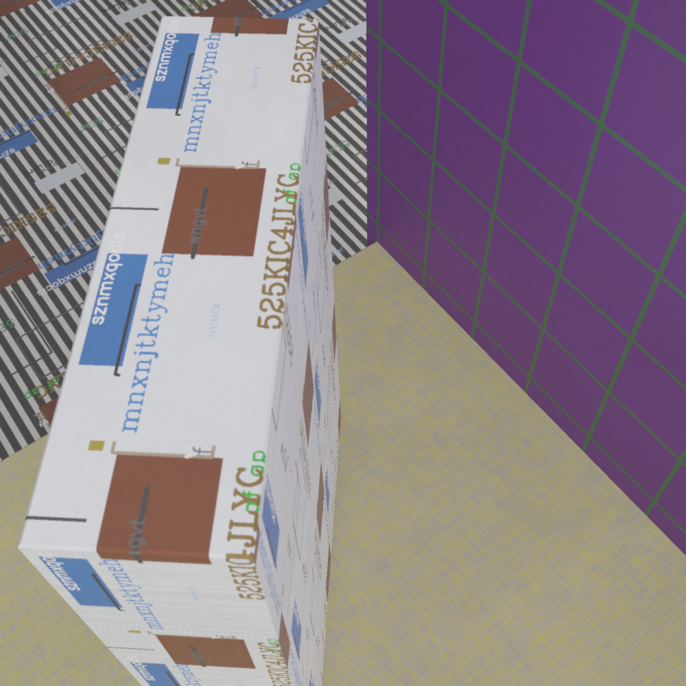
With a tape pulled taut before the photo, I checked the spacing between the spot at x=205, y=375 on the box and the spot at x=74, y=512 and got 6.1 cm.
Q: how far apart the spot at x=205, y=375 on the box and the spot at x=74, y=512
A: 6.1 cm
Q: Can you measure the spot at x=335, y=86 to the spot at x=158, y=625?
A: 239.6 cm
